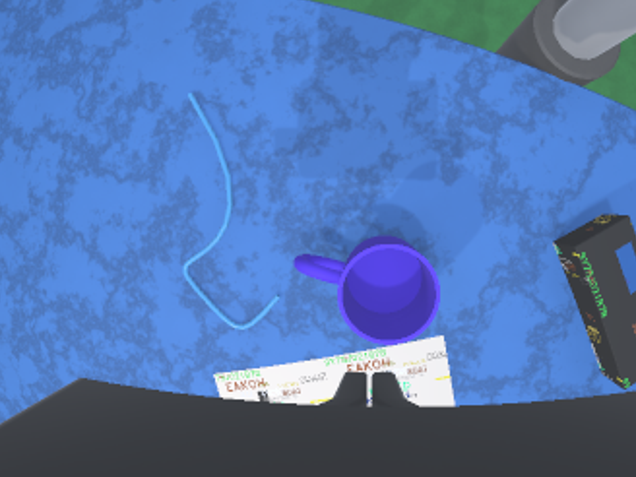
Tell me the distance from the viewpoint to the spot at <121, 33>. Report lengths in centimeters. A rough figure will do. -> ~38 cm
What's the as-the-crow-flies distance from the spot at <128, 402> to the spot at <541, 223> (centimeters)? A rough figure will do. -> ~37 cm
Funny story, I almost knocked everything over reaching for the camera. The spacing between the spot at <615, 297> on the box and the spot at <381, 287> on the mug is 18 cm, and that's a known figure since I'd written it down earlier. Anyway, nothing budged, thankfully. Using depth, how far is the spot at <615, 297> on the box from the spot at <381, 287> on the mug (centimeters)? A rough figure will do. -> 18 cm
